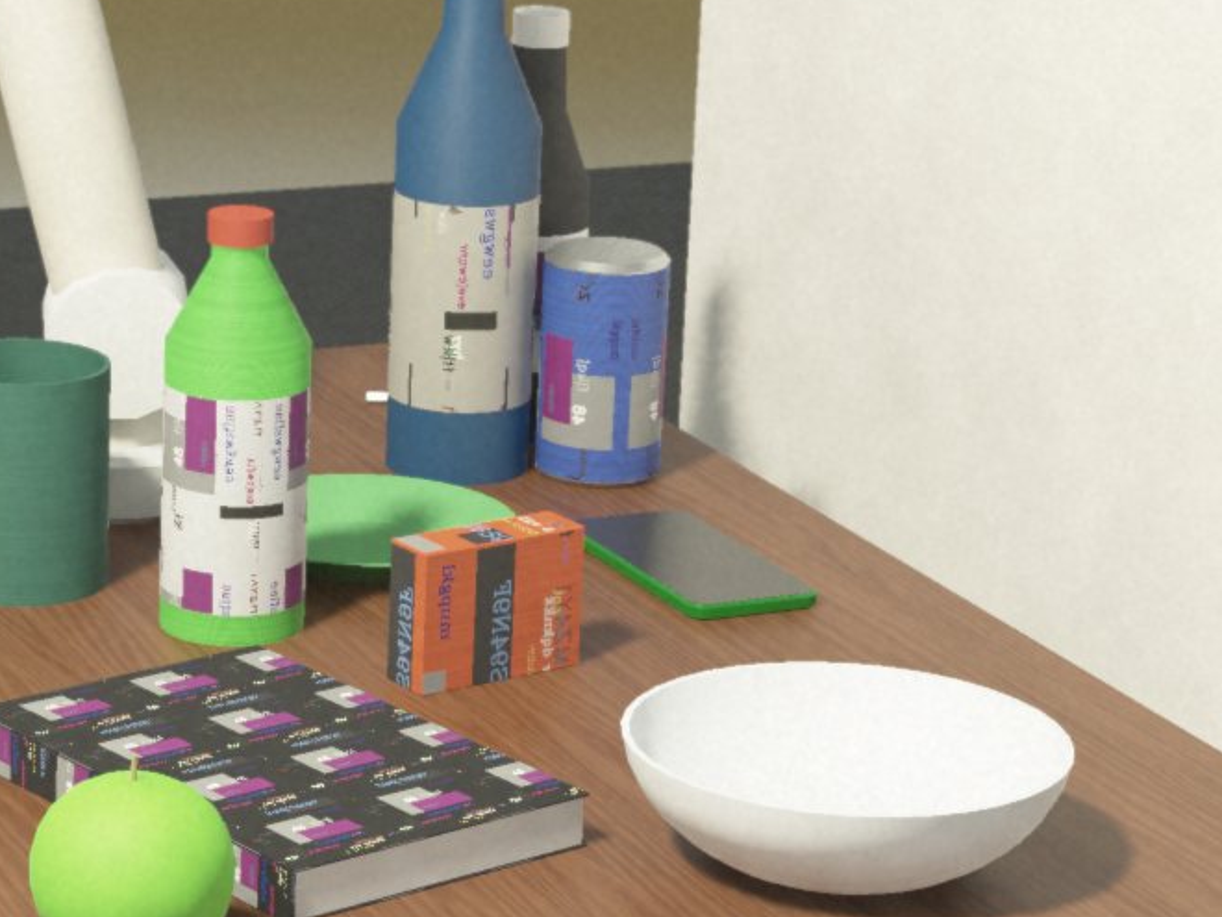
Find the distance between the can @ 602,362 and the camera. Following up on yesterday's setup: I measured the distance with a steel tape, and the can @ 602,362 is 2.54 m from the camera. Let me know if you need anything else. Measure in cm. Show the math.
Depth ≈ 254.0 cm (given)
There's nothing to calculate: the depth is 254.0 cm.
